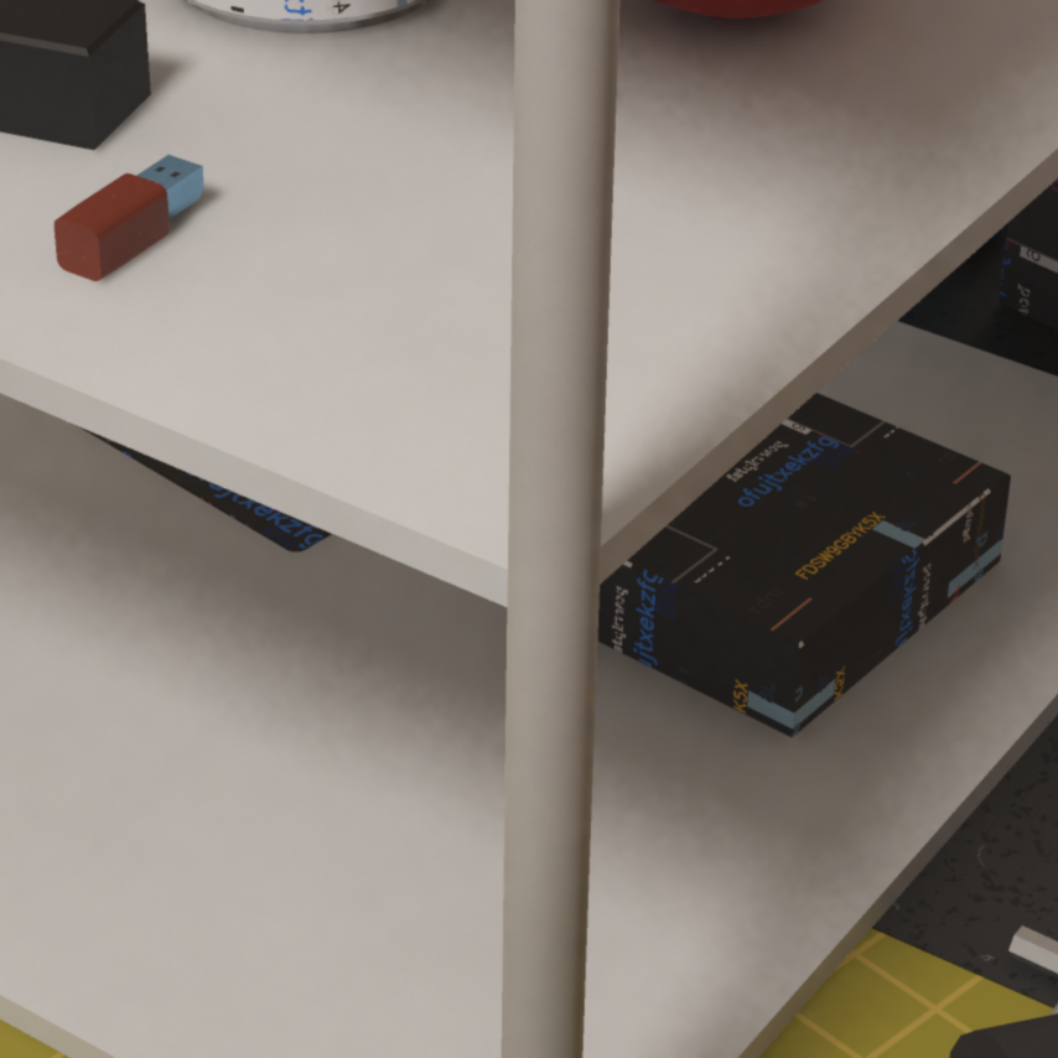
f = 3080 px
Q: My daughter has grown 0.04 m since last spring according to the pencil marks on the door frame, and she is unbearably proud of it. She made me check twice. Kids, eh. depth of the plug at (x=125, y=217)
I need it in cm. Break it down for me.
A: True size: about 1.4 cm
Opposite edges: (109, 183), (151, 246)
Size in pixels = sqrt((151 - 109)^2 + (246 - 183)^2) = 76 px
Distance = focal length * true size / size in pixels = 3080 * 1.4 / 76 = 56.7 cm
